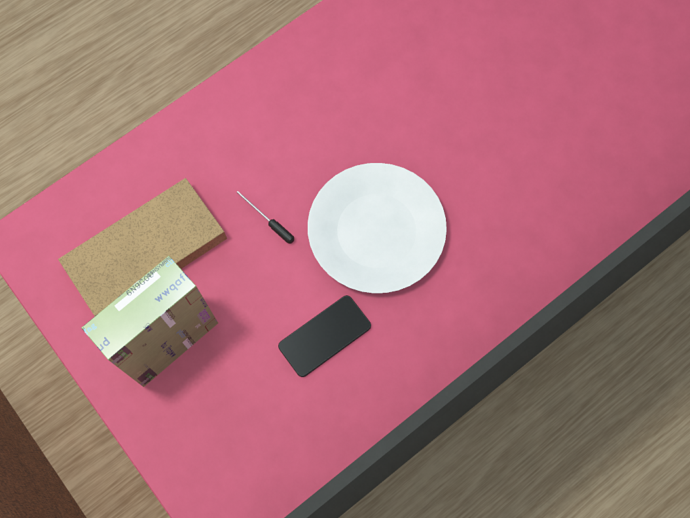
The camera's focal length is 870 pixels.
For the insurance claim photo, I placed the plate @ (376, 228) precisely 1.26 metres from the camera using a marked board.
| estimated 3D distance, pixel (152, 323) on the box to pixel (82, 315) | 0.24 metres |
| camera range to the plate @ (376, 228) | 1.26 metres |
